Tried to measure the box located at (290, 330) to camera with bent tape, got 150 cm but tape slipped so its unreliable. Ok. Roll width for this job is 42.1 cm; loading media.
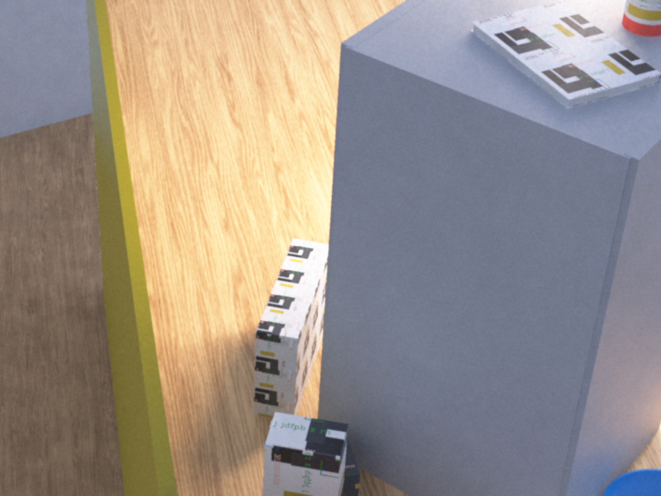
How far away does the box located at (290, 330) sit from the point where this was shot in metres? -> about 1.9 m
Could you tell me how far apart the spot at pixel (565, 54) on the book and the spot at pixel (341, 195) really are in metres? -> about 0.31 m
